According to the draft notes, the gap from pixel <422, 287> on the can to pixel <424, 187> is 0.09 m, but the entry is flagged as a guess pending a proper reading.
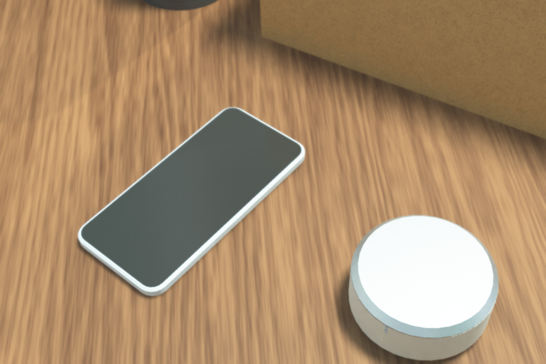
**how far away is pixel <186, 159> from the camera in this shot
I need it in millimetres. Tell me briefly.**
Its depth is about 550 millimetres.

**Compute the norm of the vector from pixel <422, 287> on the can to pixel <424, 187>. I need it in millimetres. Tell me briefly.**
Approximately 110 millimetres.

